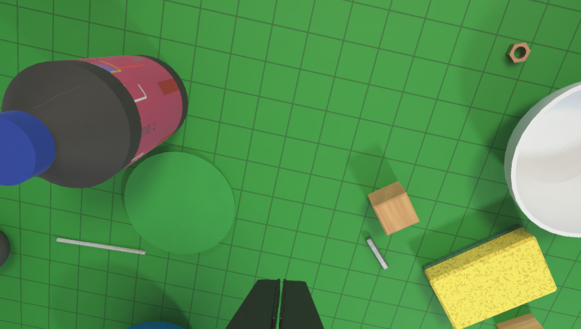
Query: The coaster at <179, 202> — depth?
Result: Roughly 0.32 metres
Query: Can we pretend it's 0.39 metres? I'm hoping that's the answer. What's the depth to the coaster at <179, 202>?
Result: Roughly 0.32 metres
